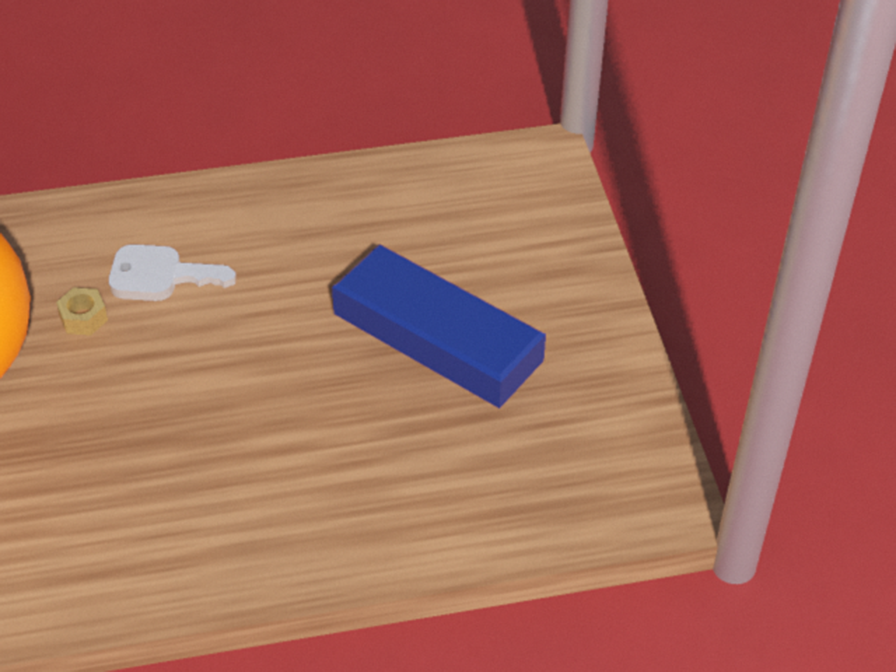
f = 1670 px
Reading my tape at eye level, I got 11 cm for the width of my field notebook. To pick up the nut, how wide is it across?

Close to 1.3 cm.

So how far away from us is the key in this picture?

The camera is 51.4 cm from the key.

